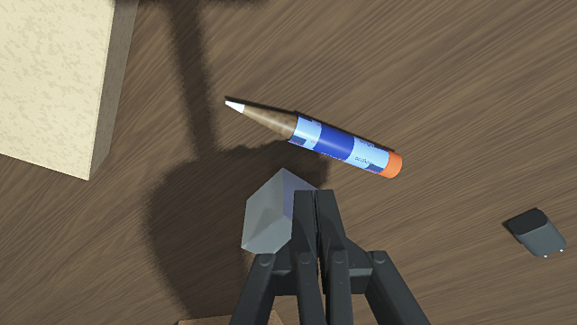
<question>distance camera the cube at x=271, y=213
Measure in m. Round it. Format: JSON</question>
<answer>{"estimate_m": 0.17}</answer>
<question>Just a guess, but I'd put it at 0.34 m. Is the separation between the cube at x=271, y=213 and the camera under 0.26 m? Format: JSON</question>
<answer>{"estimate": true}</answer>
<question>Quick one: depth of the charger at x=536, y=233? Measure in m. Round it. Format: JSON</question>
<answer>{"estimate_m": 0.22}</answer>
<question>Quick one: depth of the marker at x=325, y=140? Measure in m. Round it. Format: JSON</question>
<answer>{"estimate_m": 0.16}</answer>
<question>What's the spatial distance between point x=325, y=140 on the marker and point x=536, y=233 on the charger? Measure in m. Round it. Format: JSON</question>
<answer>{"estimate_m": 0.2}</answer>
